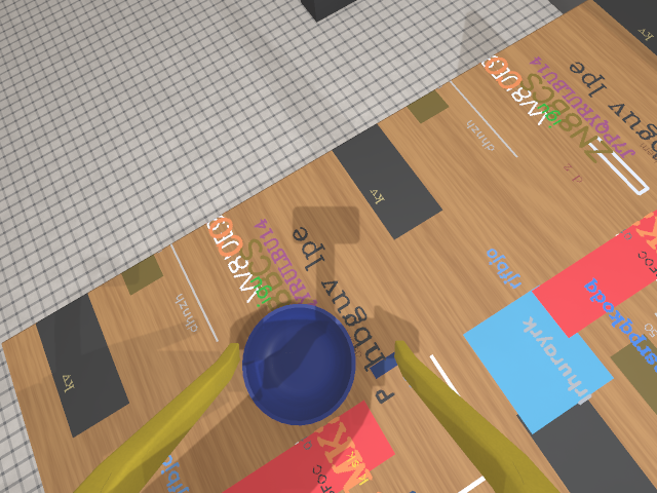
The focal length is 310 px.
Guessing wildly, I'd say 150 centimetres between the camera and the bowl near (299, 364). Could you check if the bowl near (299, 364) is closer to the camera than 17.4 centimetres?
No.
